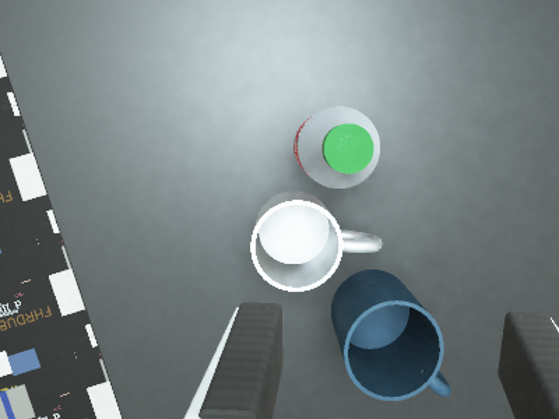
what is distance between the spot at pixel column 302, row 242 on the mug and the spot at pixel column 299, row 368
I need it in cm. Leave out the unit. 11.4
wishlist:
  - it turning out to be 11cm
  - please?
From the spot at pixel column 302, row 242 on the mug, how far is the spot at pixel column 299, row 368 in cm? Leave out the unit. 11.4
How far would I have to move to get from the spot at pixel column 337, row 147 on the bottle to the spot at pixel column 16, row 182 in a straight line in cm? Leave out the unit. 123.9
